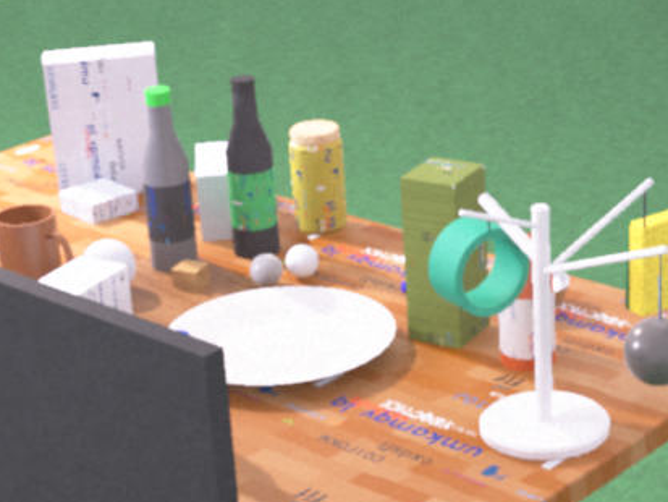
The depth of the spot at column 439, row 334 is 203 centimeters.
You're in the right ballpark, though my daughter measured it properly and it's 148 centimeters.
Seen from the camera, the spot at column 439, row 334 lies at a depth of 148 centimeters.
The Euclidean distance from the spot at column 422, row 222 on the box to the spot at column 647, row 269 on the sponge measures 20 centimeters.
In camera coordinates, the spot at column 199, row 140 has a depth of 402 centimeters.
